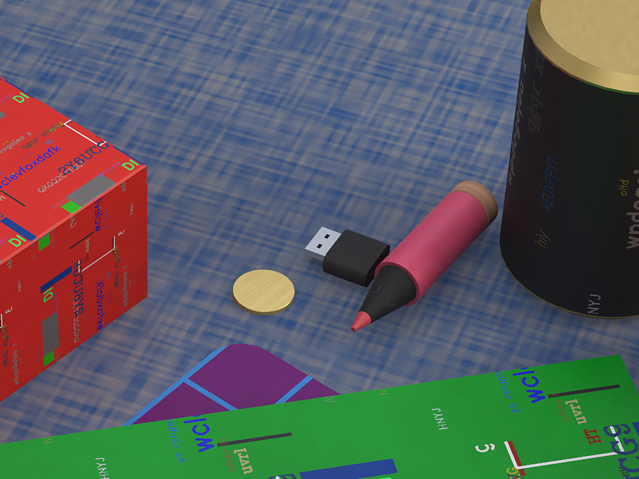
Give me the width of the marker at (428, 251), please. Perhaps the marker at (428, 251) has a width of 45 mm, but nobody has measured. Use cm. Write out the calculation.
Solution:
Depth ≈ 87.3 cm
Opposite edges: (401, 242), (438, 278)
Size in pixels = sqrt((438 - 401)^2 + (278 - 242)^2) = 52 px
Focal length ≈ 2430 px
Real size = depth * size in pixels / focal length = 87.3 * 52 / 2430 = 1.9 cm
